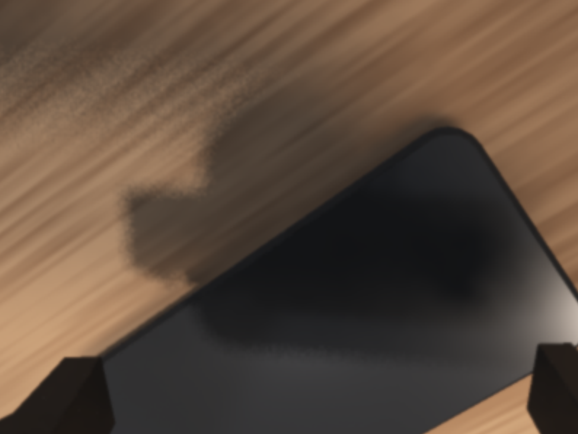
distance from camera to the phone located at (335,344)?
146 mm
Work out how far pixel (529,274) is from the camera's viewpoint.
131 mm
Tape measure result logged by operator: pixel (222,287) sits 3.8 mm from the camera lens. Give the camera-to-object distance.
It looks closer to 149 mm, so I'd double-check that 3.8 mm.
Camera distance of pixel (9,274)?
171 mm
